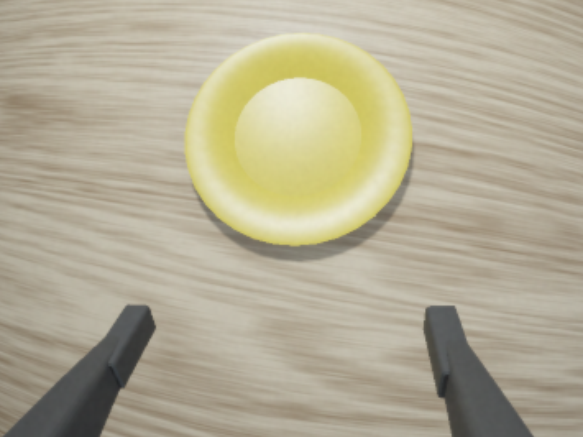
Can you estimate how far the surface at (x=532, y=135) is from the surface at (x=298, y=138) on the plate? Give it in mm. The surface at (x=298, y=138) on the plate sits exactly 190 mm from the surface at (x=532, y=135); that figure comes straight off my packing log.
190 mm

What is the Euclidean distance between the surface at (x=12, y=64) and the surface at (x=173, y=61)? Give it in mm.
Roughly 192 mm

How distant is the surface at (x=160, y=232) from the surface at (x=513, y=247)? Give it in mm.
Roughly 267 mm

